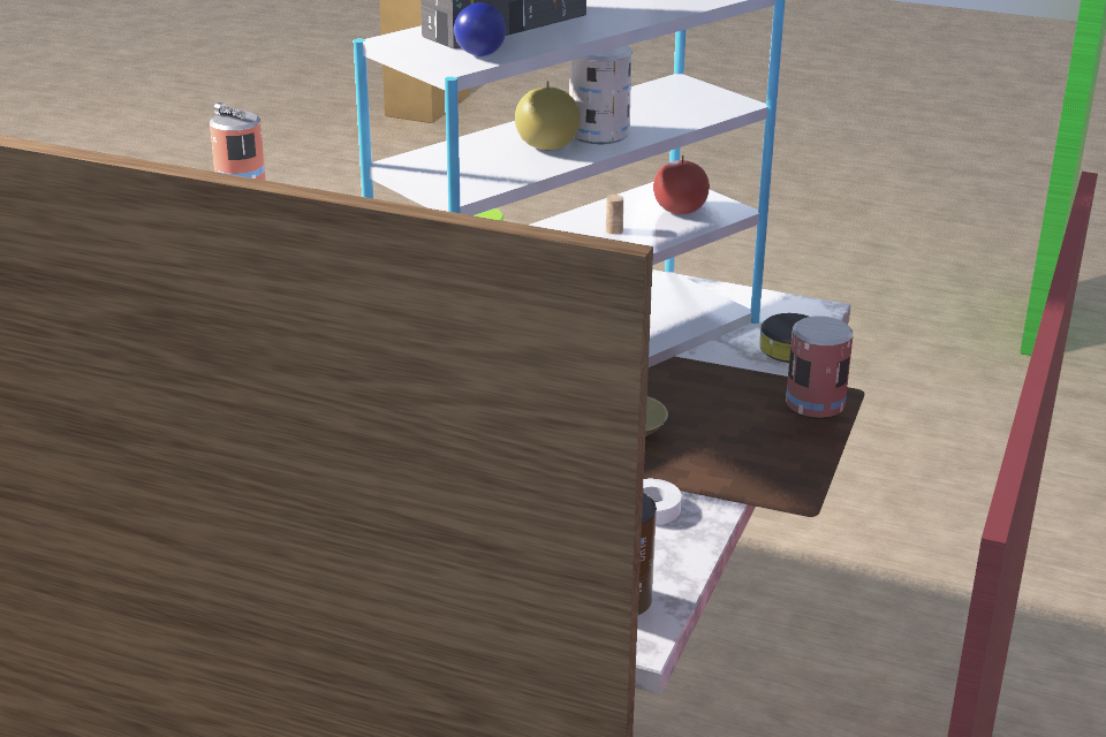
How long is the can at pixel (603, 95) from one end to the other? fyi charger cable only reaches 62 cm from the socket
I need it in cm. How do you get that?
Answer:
Depth ≈ 188.1 cm
Endpoints: (601, 52), (601, 143)
Apparent size = 143 - 52 = 91 px
Focal length ≈ 1580 px
True size = depth · apparent size / focal length = 188.1 · 91 / 1580 = 10.8 cm
